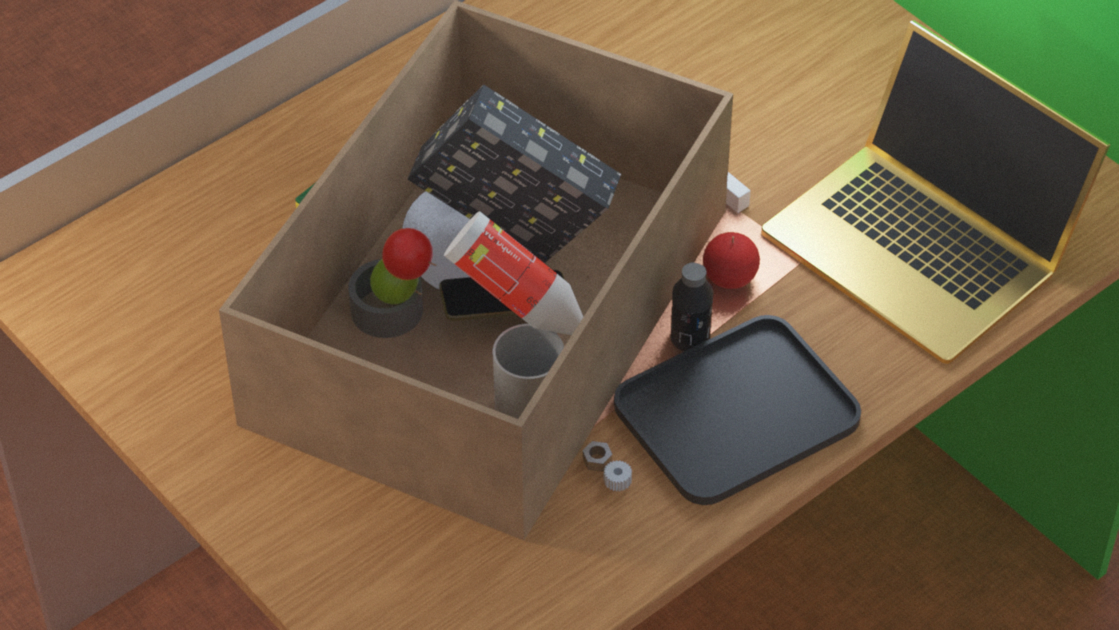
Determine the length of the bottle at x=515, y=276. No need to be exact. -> 18 centimeters.
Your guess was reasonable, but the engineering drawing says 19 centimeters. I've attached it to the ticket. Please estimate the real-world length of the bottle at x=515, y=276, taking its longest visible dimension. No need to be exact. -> 19 centimeters.
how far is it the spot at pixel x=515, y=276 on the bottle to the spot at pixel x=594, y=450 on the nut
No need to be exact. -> 25 centimeters.
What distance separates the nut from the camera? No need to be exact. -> 326 centimeters.
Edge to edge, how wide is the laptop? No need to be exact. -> 33 centimeters.
